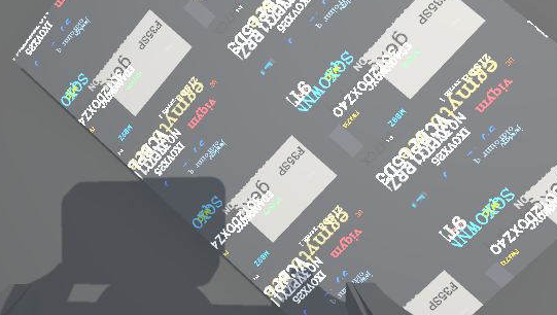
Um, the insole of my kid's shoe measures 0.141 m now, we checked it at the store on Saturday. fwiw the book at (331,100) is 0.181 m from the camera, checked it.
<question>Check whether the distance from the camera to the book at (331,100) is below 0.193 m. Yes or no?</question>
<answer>yes</answer>
